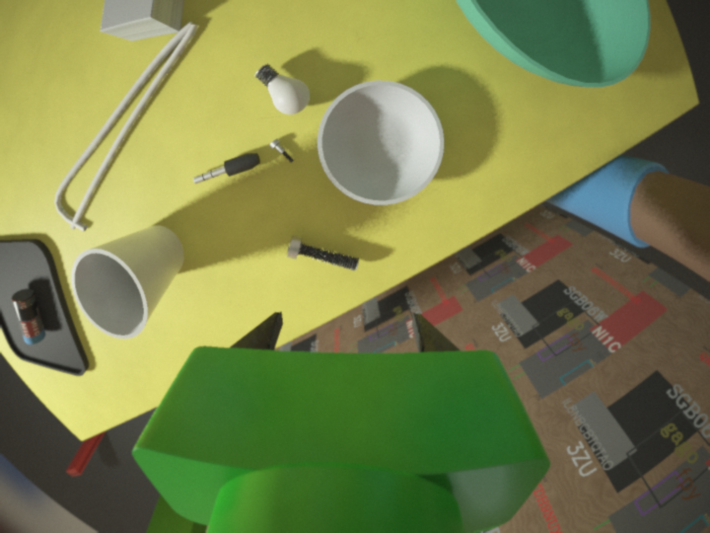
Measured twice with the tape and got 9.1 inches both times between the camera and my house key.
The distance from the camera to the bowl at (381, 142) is 9.3 inches.
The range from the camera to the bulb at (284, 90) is 7.8 inches.
